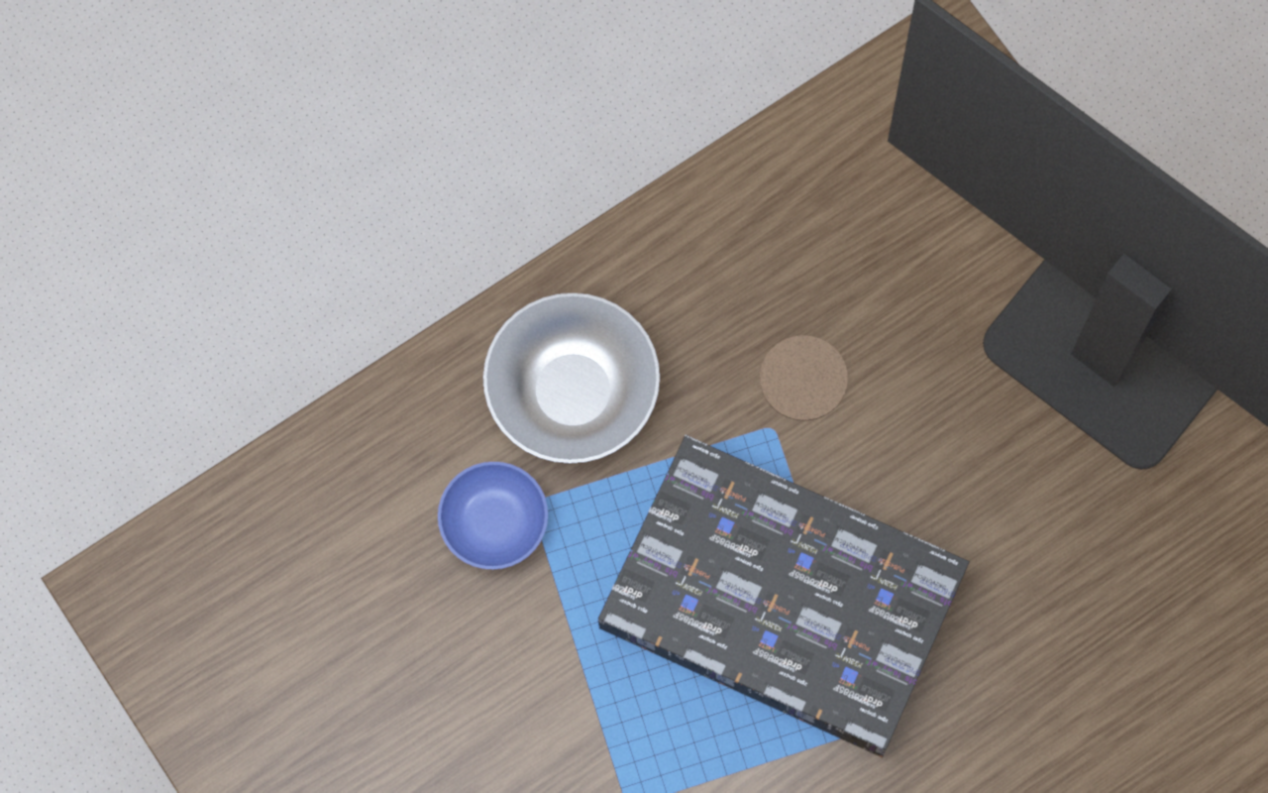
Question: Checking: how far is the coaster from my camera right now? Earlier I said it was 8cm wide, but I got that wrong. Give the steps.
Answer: True span ≈ 8.7 cm
Endpoints: (773, 347), (833, 407)
Apparent span = √((833 − 773)² + (407 − 347)²) = 85 px
Focal length ≈ 2960 px
Distance = focal length × true span / apparent span = 2960 × 8.7 / 85 = 303.0 cm
